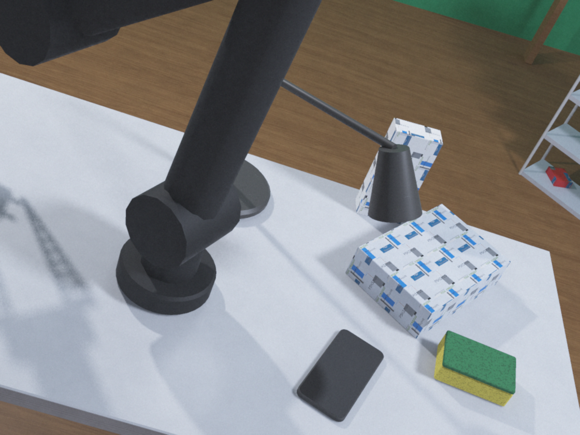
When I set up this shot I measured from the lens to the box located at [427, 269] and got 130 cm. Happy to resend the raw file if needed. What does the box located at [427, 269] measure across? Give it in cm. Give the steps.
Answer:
Distance from the camera: about 130.0 cm (from the question)
Opposite edges: (389, 231), (467, 303)
Apparent span = sqrt((467 - 389)^2 + (303 - 231)^2) = 106 px
Focal length: about 860 px
True span = distance from the camera * apparent span / focal length = 130.0 * 106 / 860 = 16.0 cm
